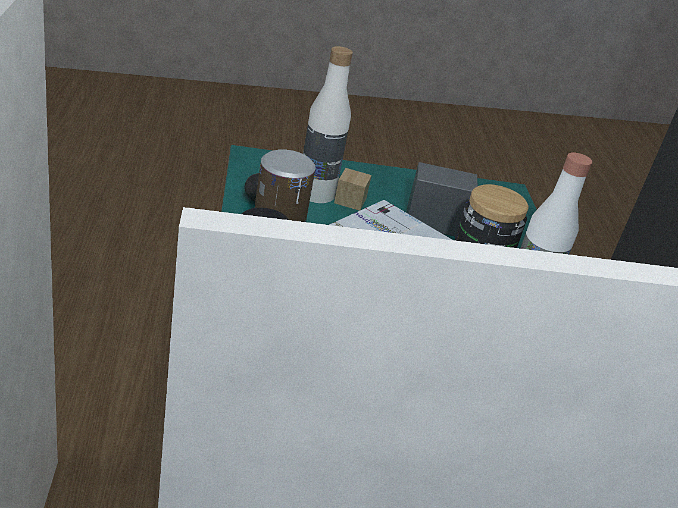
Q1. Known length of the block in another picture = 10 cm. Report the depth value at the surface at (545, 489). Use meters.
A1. 0.571 m.

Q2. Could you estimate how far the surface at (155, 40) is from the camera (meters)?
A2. 3.414 m.

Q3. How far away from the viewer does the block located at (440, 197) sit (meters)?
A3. 1.181 m.

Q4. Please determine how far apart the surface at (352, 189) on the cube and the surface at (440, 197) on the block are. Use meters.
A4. 0.133 m.

